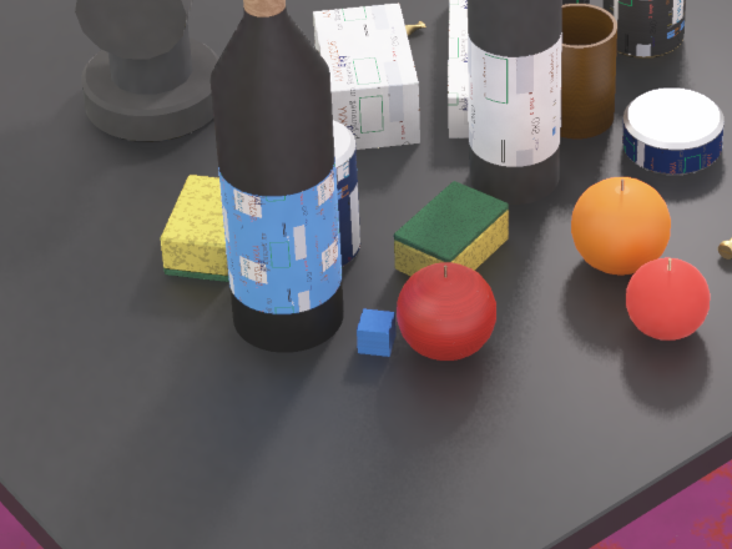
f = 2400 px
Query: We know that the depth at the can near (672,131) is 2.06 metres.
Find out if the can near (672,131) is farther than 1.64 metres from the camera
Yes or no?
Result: Yes.
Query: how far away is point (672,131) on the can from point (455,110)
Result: Going straight from point (672,131) on the can to point (455,110) covers 0.19 metres.
